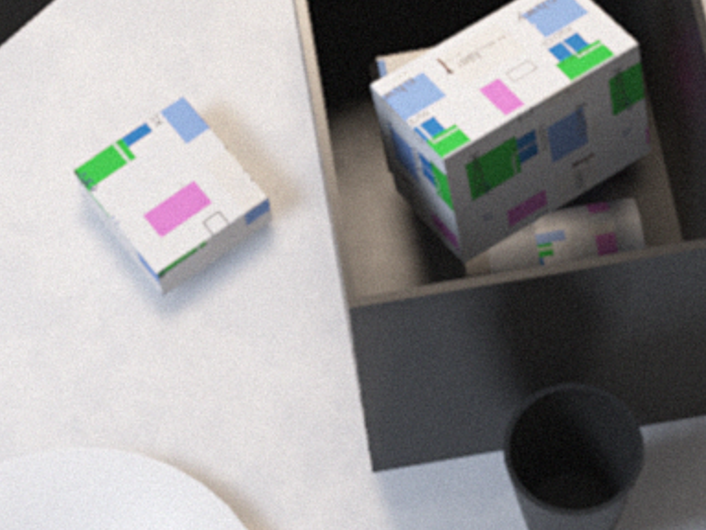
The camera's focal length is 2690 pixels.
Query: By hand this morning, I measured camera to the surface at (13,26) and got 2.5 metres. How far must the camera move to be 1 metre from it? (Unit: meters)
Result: 1.5
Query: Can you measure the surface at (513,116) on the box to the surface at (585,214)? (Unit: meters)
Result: 0.22
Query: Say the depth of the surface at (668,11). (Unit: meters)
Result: 1.79
